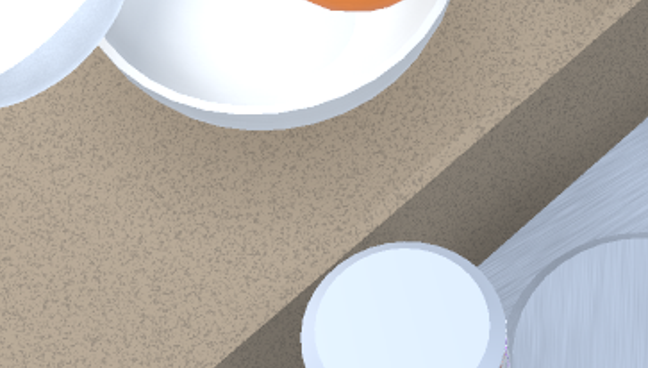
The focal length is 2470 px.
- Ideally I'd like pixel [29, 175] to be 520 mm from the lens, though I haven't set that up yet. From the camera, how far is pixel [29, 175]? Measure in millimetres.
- 819 mm.
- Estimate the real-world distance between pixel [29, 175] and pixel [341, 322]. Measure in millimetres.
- 213 mm.
